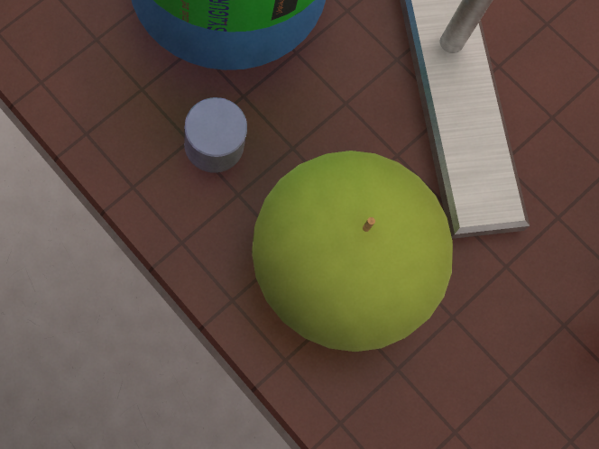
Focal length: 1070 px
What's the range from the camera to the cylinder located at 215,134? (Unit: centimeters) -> That's 41.9 centimetres.
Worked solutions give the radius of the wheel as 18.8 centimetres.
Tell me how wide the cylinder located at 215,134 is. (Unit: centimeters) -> About 2.4 centimetres across.
